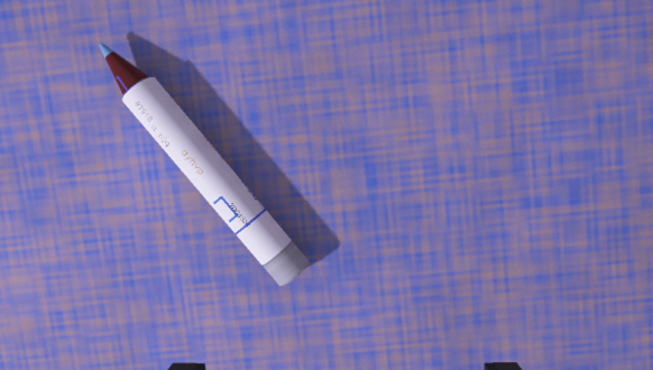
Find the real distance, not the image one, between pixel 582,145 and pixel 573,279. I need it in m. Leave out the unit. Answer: 0.066
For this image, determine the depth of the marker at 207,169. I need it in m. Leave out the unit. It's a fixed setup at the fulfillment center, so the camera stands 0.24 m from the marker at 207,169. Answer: 0.24
